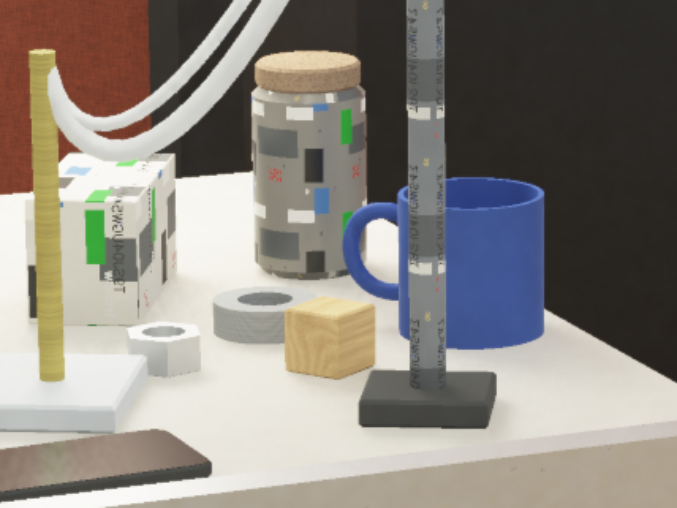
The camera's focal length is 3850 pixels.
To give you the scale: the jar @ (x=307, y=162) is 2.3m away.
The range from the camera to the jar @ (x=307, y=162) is 2.3m.
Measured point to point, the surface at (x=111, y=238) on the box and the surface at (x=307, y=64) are 0.2m apart.
